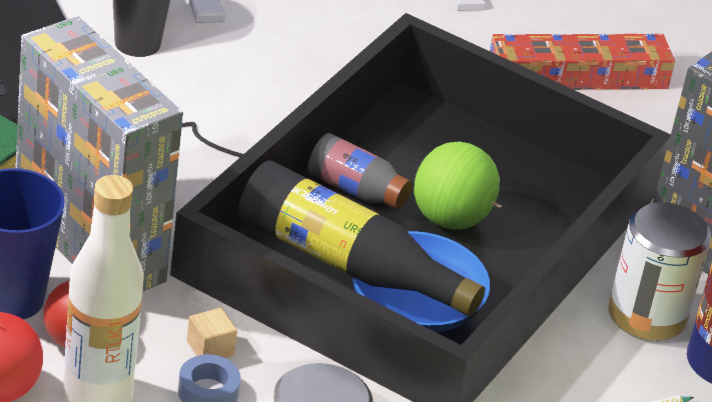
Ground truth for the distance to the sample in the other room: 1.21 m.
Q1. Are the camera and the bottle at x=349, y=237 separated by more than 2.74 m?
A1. No

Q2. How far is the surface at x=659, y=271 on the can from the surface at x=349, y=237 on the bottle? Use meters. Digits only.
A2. 0.28

